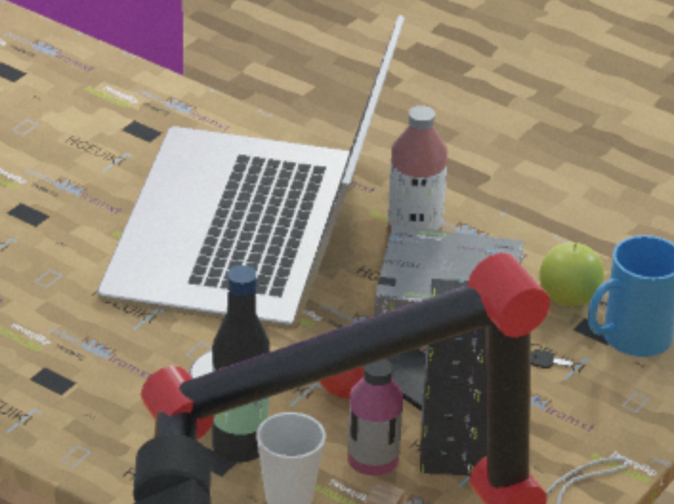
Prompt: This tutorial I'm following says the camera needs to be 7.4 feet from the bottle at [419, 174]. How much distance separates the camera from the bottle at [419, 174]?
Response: 9.9 feet or so.

